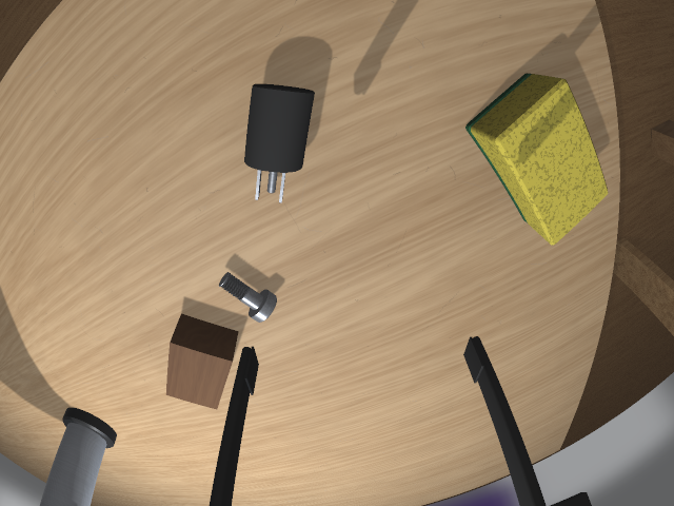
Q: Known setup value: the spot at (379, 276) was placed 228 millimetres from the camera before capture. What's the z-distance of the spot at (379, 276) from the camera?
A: 228 millimetres
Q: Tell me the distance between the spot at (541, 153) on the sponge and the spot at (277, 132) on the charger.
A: approximately 139 millimetres
